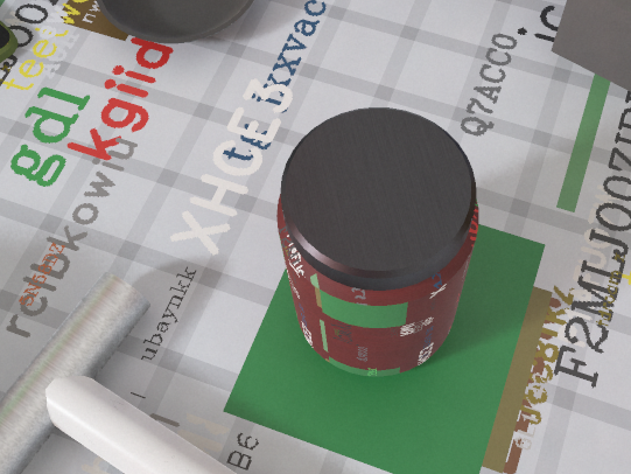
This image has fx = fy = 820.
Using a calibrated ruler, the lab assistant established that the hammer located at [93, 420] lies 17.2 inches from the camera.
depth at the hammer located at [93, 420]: 17.2 inches
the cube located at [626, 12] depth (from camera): 19.5 inches
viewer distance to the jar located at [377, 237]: 13.8 inches
